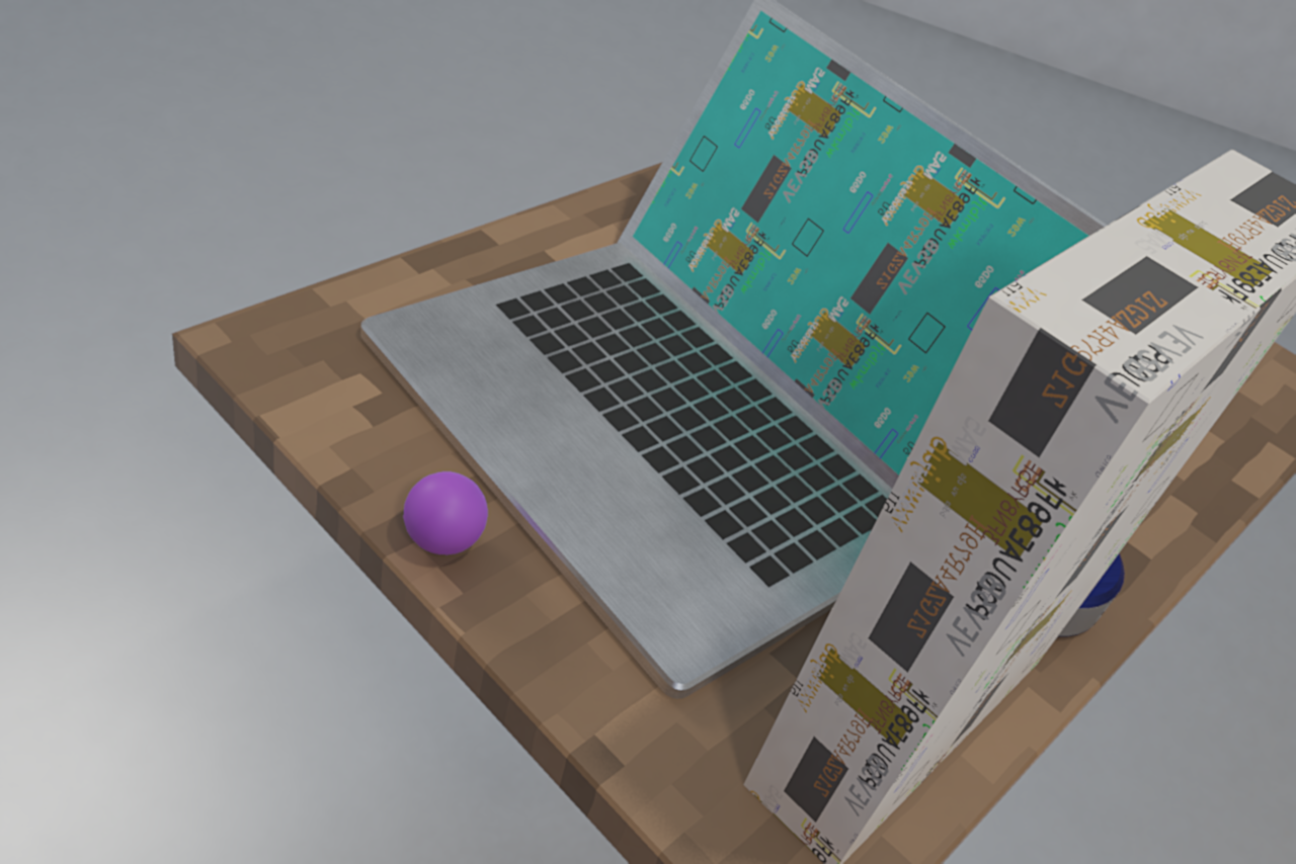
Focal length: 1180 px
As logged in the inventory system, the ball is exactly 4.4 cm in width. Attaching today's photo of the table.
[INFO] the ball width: 4.4 cm
